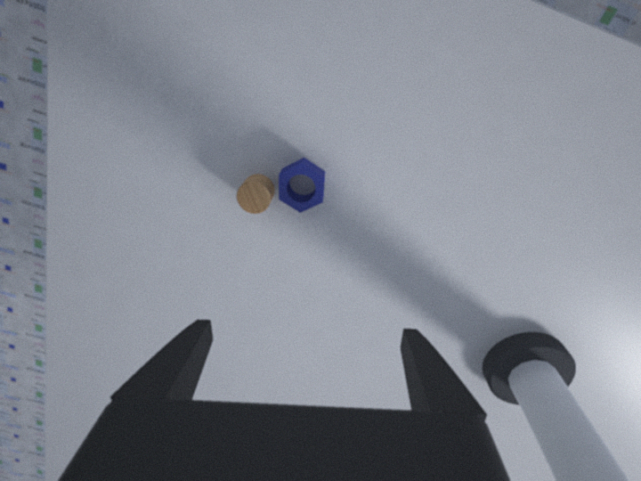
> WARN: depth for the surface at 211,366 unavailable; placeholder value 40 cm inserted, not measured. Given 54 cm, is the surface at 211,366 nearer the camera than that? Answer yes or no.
Yes.
